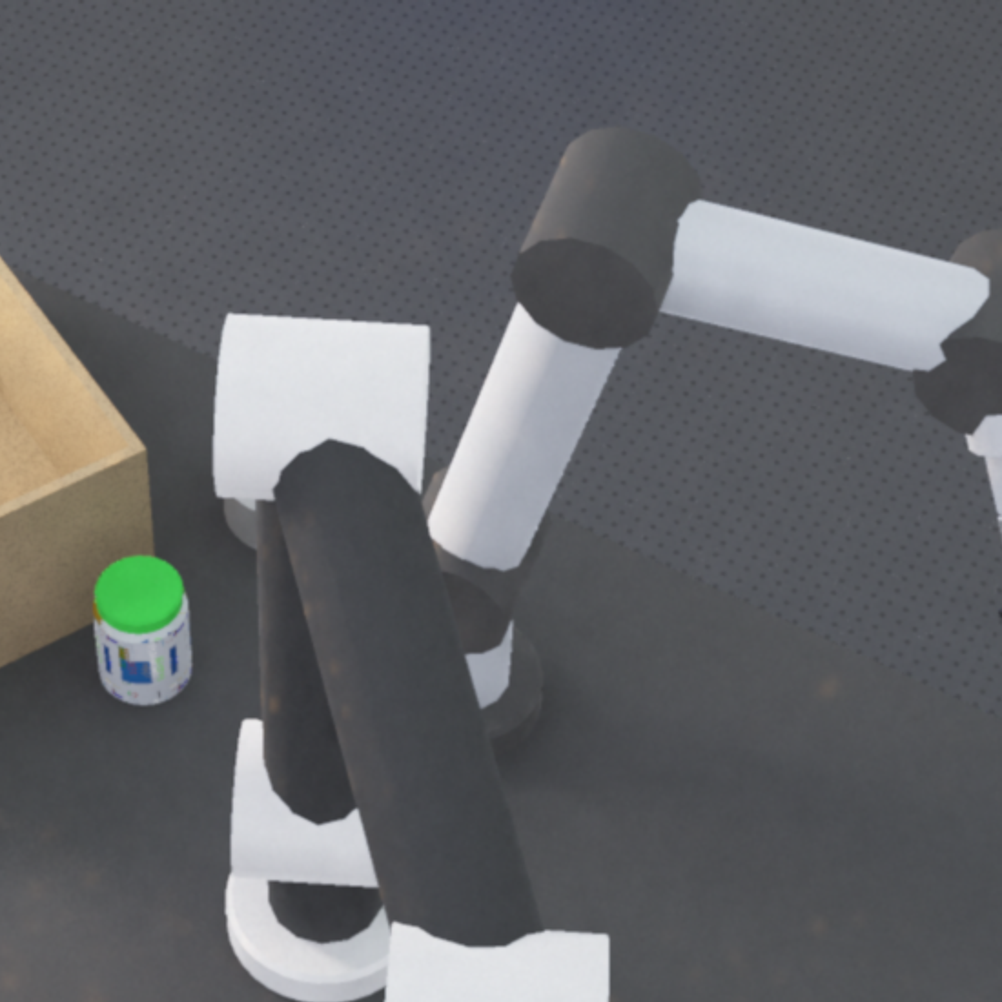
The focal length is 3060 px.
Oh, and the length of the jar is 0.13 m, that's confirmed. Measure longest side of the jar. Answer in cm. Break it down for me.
Actual size = 13.0 cm (as stated)
Answer: 13.0 cm
